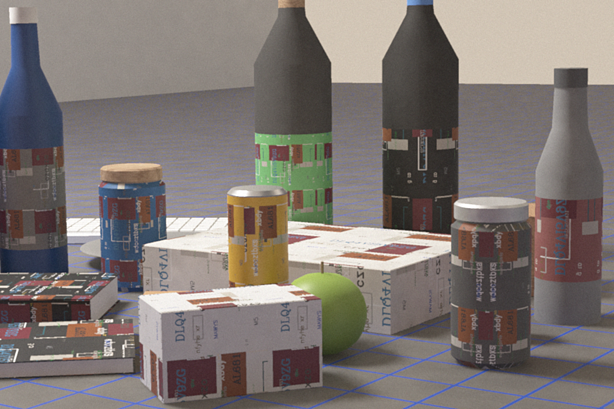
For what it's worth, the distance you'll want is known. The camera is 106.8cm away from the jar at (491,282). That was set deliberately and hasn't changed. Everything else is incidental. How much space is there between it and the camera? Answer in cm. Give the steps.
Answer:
Depth: about 106.8 cm (from the question)
Answer: 106.8 cm
